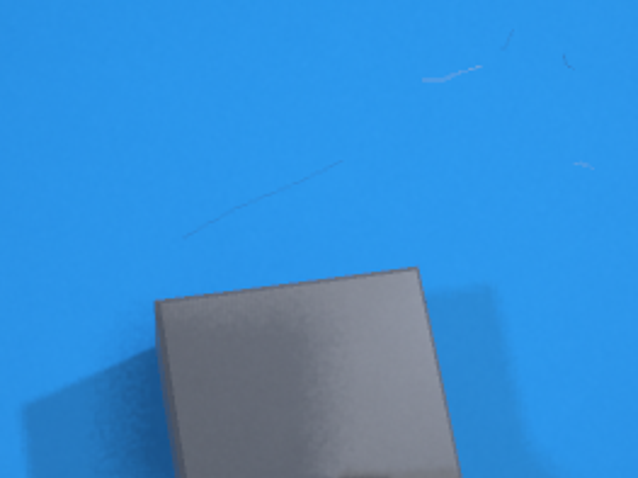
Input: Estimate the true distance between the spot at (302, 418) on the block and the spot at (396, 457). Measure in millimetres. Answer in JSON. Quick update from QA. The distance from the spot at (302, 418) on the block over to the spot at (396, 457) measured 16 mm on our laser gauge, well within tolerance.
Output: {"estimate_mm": 16}
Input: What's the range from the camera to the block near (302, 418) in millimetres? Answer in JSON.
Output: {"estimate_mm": 128}
